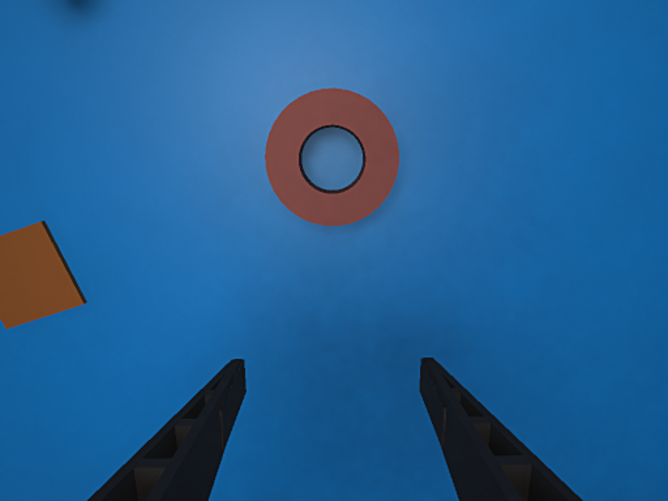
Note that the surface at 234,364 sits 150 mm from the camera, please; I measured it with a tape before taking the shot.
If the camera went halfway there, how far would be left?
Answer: 75 mm
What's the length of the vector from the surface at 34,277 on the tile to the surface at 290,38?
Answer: approximately 189 mm
